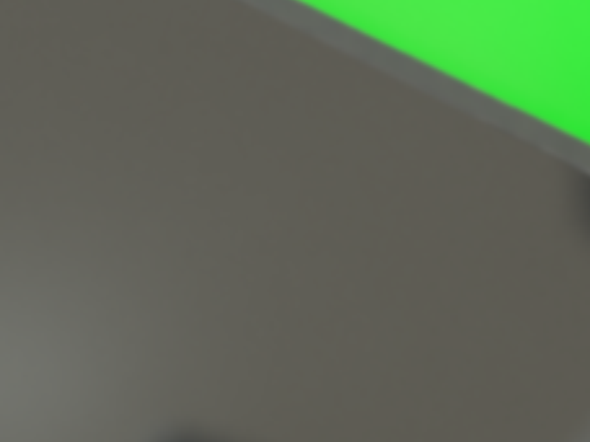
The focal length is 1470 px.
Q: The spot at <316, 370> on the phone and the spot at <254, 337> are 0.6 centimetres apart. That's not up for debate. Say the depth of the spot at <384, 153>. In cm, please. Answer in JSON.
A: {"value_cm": 11.9}
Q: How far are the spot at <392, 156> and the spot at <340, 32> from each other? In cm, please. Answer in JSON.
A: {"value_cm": 1.1}
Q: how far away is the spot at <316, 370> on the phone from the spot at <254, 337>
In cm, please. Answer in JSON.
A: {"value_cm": 0.6}
